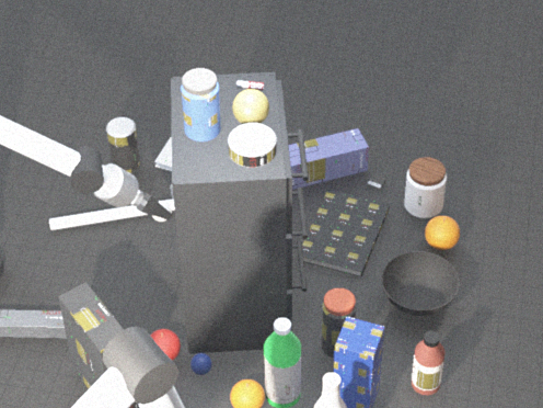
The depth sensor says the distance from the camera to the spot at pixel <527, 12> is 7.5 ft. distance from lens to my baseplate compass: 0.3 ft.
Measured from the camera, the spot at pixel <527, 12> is 7.5 ft away.
